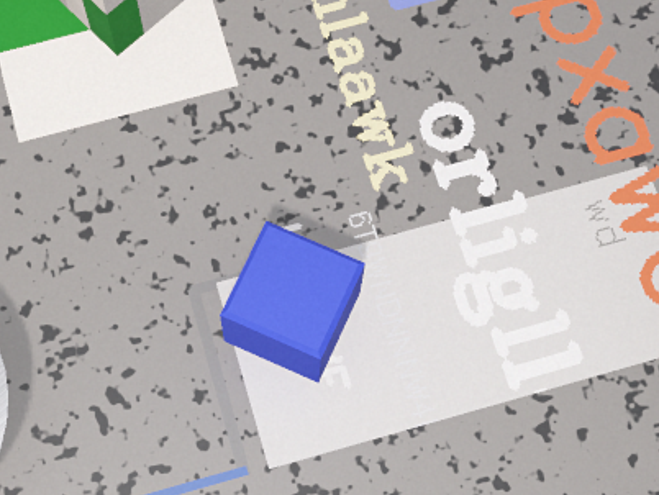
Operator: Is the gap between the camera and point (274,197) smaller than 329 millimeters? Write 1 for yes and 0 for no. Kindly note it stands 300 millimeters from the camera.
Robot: 1
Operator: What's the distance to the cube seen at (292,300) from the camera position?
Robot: 268 millimeters.
